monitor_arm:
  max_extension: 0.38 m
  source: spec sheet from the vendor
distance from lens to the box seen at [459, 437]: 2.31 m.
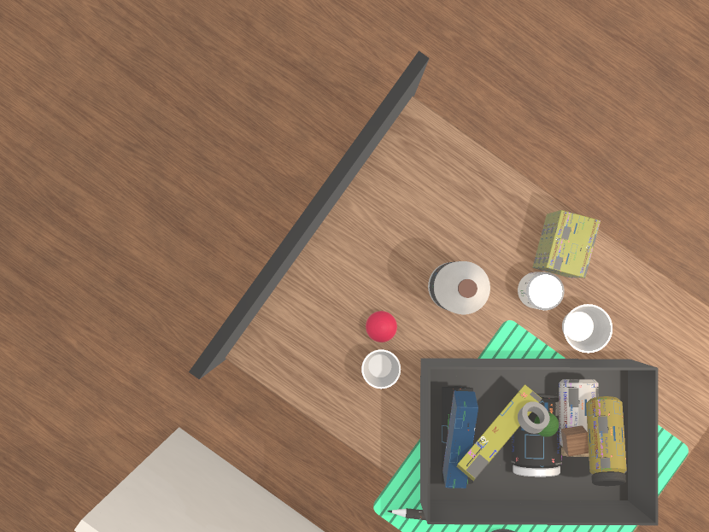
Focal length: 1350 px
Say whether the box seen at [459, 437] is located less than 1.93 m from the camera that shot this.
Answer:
nope
